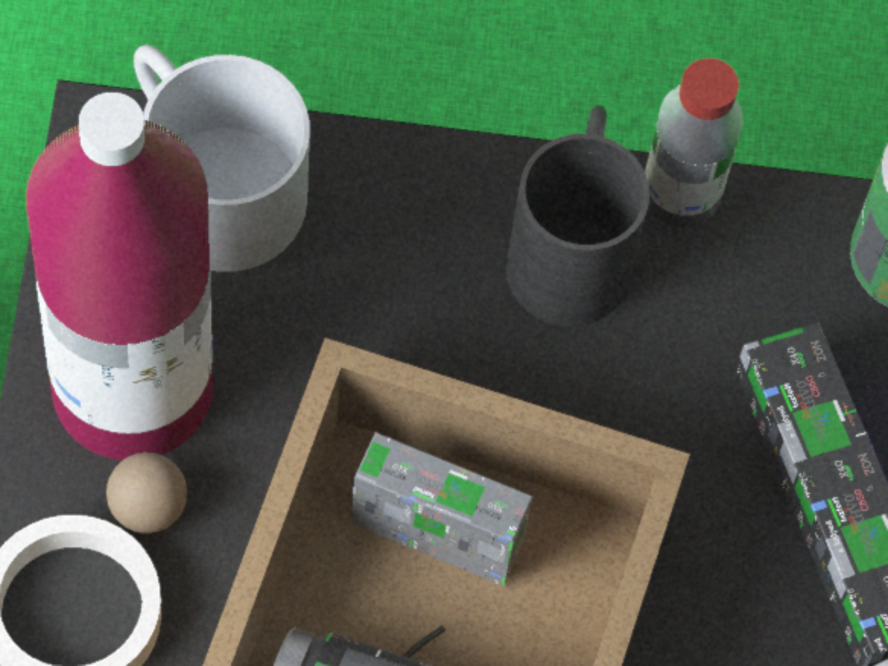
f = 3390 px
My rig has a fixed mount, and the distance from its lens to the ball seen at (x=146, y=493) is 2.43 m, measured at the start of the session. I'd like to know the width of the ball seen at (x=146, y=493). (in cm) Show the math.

Distance ~ 243.0 cm (from the question)
Endpoints: (118, 520), (173, 465)
Size in pixels = sqrt((173 - 118)**2 + (520 - 465)**2) = 78 px
Real size = distance * size in pixels / focal length = 243.0 * 78 / 3390 = 5.6 cm
